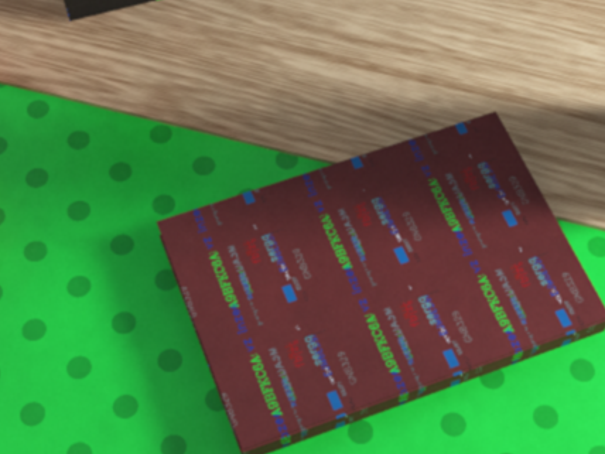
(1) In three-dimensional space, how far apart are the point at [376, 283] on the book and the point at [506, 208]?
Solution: 74 millimeters
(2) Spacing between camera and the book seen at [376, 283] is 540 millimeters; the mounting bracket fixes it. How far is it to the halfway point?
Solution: 270 millimeters
